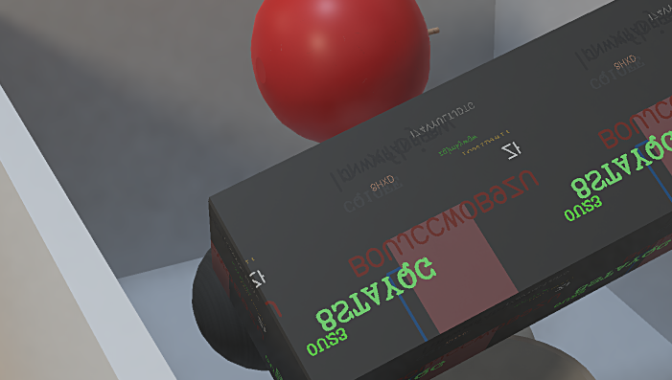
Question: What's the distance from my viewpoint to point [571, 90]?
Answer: ~46 cm

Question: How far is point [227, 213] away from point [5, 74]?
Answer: ~24.4 cm

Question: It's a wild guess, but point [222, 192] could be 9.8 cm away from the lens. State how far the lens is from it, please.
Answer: ~44.1 cm

